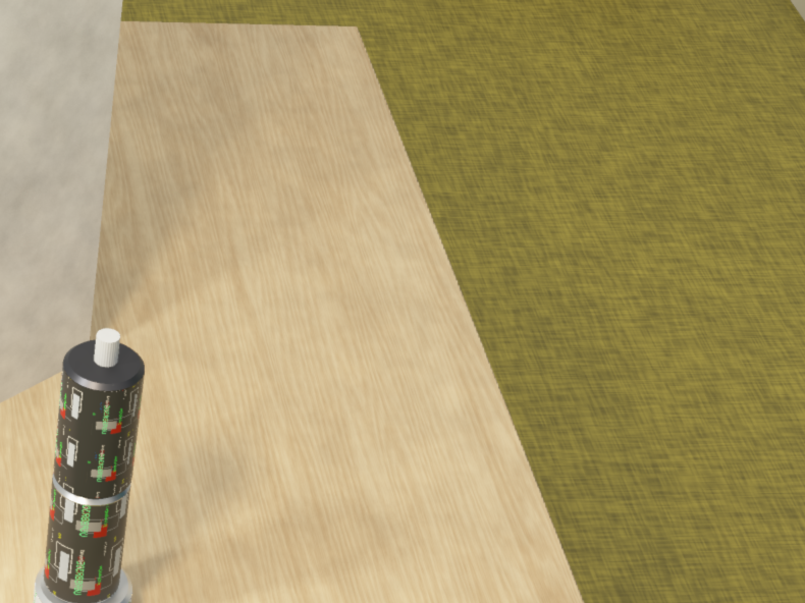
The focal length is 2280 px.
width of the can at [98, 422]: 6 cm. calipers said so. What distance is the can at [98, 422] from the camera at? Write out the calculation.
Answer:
Physical span = 6.0 cm (as stated)
Edges: (58, 415), (137, 424)
Apparent span = sqrt((137 - 58)^2 + (424 - 415)^2) = 80 px
Depth = focal length * physical span / apparent span = 2280 * 6.0 / 80 = 171.0 cm
